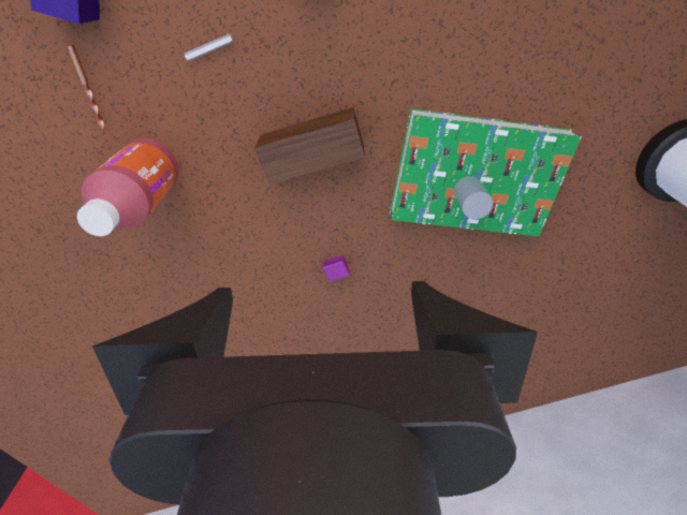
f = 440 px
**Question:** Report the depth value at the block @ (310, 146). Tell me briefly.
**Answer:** 438 millimeters, roughly.

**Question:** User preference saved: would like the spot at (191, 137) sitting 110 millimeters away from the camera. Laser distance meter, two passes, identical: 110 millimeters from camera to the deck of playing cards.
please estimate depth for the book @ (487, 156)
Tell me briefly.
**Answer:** Roughly 464 millimeters from the viewpoint.

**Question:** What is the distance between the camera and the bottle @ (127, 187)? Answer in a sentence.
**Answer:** The bottle @ (127, 187) sits about 402 millimeters away.

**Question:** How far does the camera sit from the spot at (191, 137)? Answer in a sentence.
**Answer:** The depth is 478 millimeters.

